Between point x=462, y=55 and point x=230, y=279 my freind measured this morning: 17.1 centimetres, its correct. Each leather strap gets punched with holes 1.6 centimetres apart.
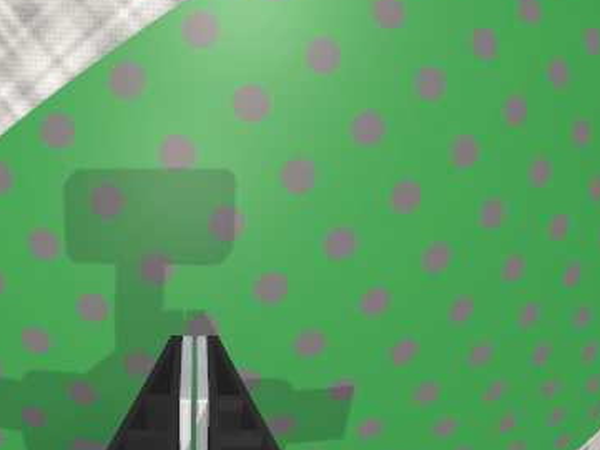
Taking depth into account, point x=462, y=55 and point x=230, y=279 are 17.1 centimetres apart.
